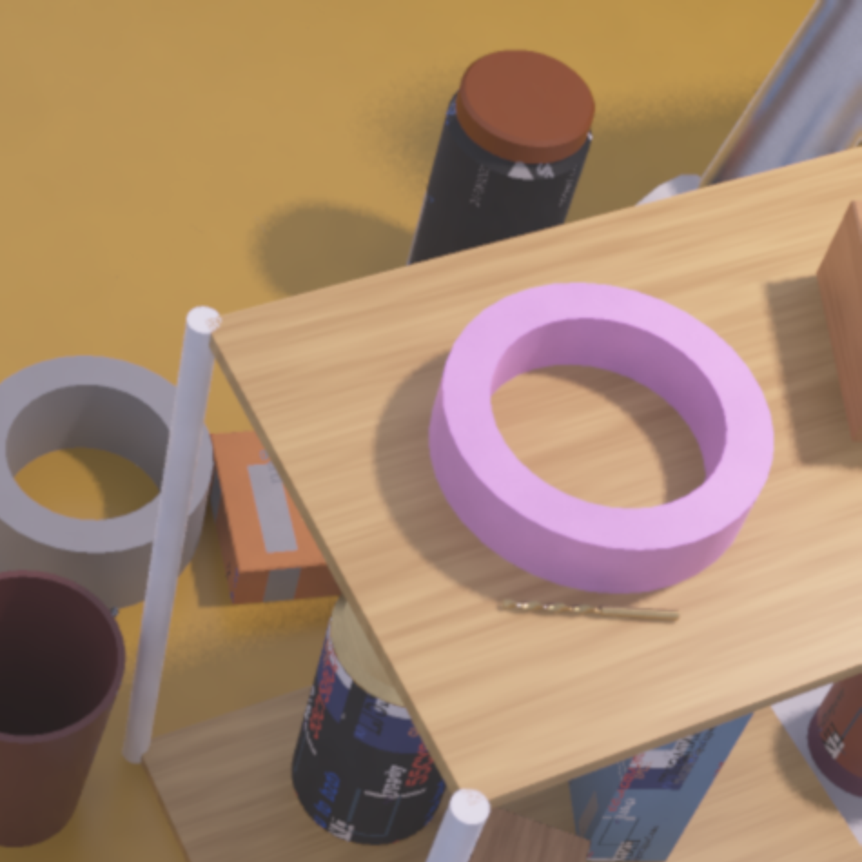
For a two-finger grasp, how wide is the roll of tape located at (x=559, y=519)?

103 mm

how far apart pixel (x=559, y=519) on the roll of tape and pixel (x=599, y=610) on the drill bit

Close to 32 mm.

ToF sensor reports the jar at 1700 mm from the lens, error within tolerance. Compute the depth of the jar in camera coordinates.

According to the information above, 1700 mm.

